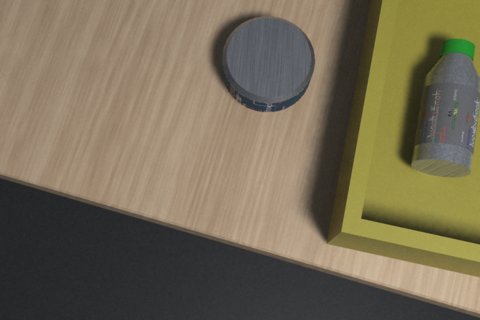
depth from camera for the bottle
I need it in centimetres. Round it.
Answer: Roughly 58 centimeters.
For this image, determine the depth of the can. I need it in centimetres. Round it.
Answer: Roughly 61 centimeters.
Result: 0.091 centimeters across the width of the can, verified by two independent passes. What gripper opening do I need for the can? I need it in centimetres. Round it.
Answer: I think there's been a mix-up: it looks like 8 centimeters, not 0.091 centimeters.
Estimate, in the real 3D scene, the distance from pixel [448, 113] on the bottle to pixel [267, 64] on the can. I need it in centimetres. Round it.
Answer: Roughly 16 centimeters.
